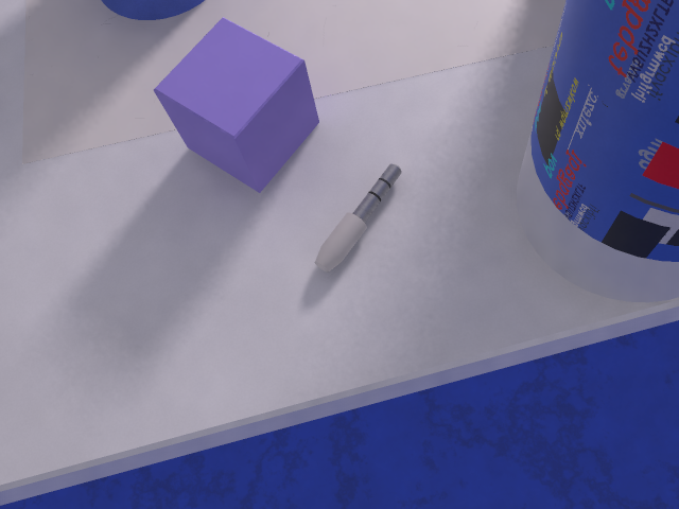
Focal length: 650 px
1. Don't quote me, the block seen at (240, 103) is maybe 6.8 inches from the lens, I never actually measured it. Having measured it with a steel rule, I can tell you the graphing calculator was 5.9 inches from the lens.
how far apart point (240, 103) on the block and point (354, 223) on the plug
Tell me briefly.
About 2.6 inches apart.
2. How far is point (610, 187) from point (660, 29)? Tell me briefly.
2.4 inches or so.
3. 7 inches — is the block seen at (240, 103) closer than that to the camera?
no
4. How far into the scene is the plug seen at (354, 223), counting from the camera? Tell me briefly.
Maybe 10.4 inches.
